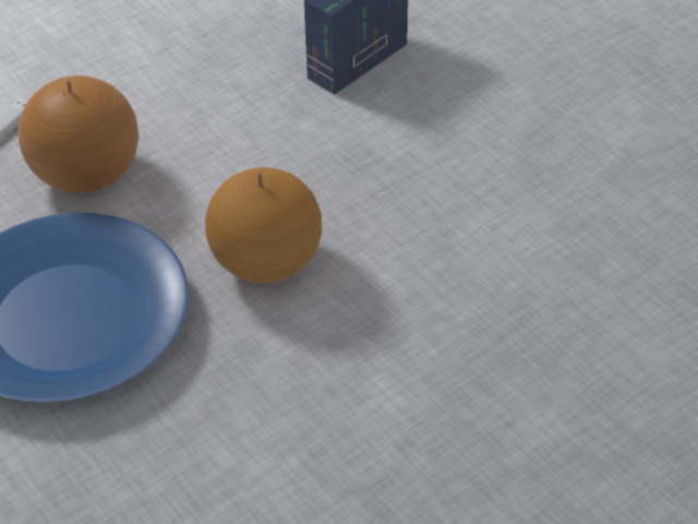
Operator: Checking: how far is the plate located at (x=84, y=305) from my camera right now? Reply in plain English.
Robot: I'd estimate 92.9 centimeters.
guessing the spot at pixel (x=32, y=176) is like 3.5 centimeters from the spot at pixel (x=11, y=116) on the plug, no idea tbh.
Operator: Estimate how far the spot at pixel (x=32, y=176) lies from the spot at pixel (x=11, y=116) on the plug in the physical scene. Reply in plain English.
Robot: 6 centimeters
